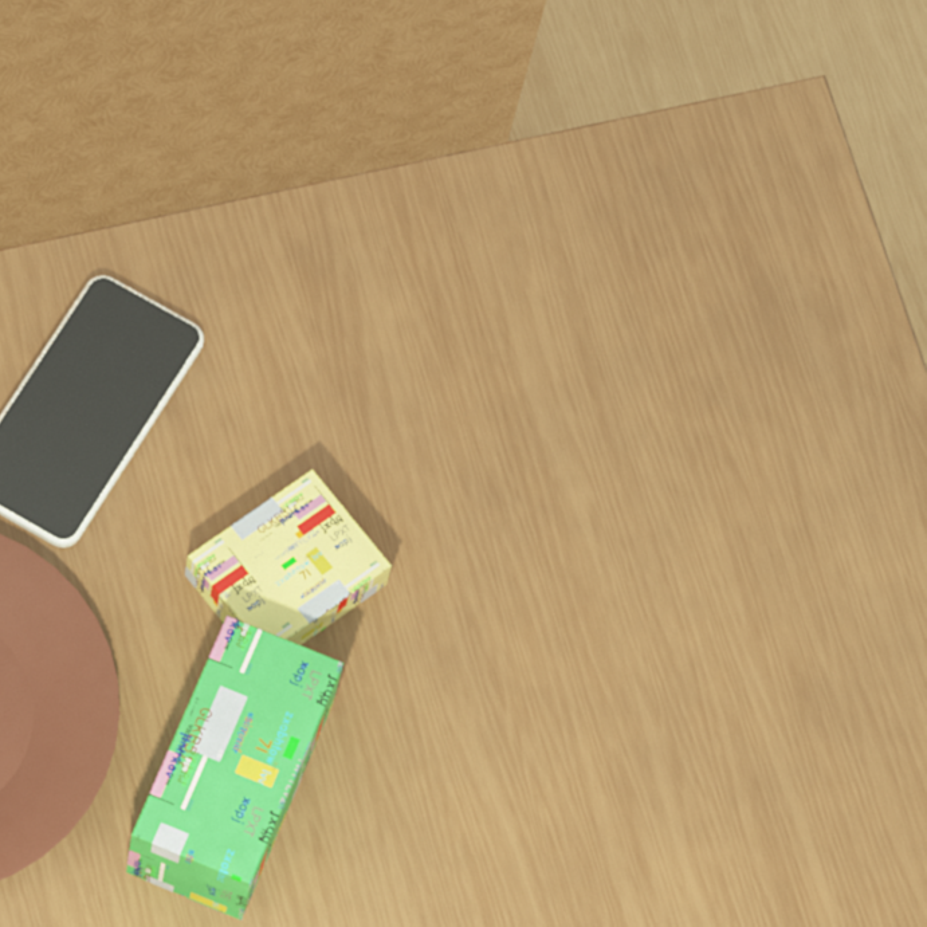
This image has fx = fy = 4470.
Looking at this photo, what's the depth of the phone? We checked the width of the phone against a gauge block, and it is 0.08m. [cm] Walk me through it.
Actual size ≈ 8.0 cm, as given
Opposite edges: (27, 375), (137, 446)
Size in pixels = √((137 − 27)² + (446 − 375)²) = 131 px
Distance from the camera = focal length × actual size / size in pixels = 4470 × 8.0 / 131 = 273.0 cm
